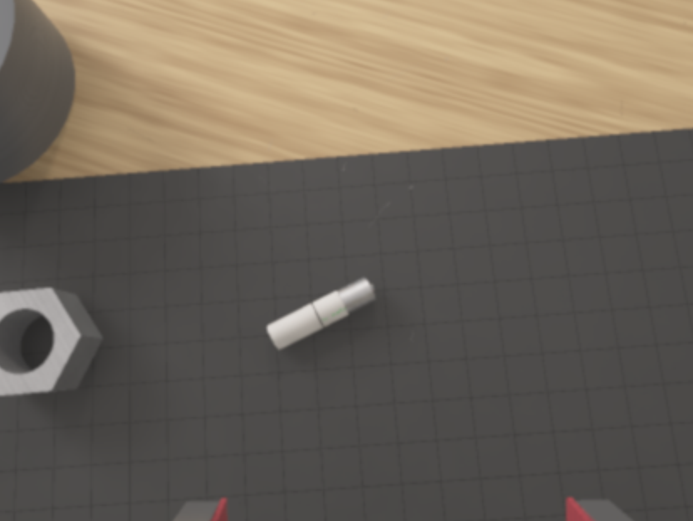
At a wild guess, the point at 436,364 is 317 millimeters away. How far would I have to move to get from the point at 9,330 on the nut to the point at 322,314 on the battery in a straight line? approx. 124 millimeters
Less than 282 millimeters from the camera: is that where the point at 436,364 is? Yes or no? yes
